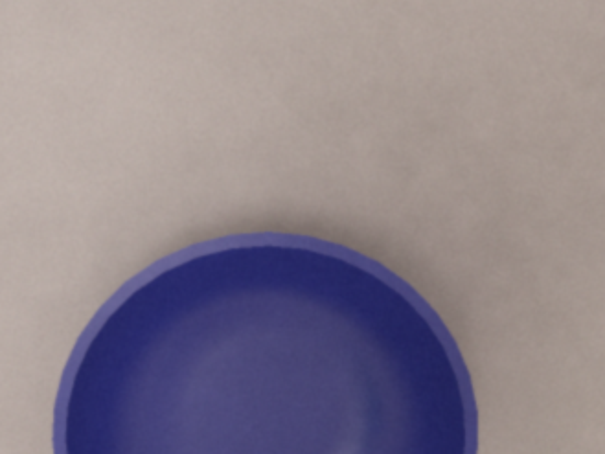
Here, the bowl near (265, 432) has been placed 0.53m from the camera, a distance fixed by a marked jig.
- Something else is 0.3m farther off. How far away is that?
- 0.83m
